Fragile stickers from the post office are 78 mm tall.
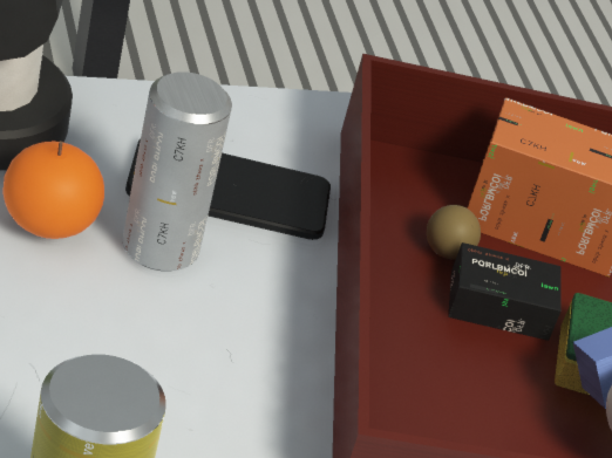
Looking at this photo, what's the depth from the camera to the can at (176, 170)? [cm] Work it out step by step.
True size ≈ 5.2 cm
Opposite edges: (136, 163), (215, 179)
Size in the image = √((215 − 136)² + (179 − 163)²) = 81 px
Focal length ≈ 1760 px
Distance from the camera = focal length × true size / size in the image = 1760 × 5.2 / 81 = 113.0 cm
